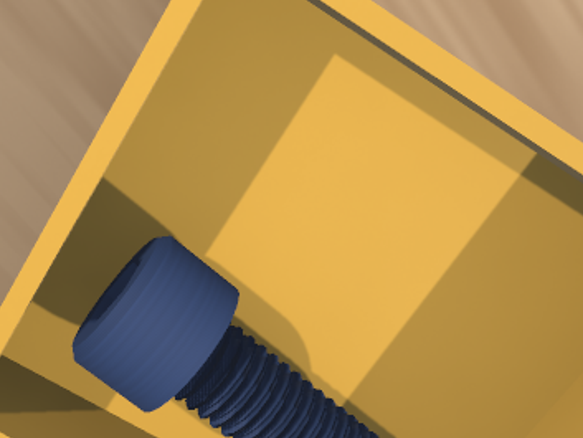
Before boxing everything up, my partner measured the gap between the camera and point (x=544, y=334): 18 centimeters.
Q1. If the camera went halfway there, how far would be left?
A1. 9 centimeters

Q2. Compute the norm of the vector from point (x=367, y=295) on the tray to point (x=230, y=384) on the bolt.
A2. Around 3.9 centimeters

